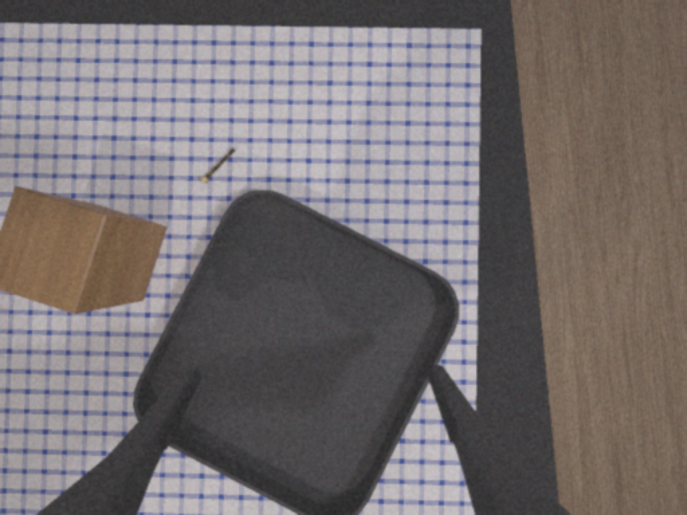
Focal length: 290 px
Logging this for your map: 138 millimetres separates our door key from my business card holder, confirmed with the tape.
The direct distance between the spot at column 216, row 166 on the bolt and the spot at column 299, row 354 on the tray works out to 124 millimetres.
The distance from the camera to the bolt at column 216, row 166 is 172 millimetres.
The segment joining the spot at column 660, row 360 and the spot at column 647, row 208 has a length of 488 millimetres.
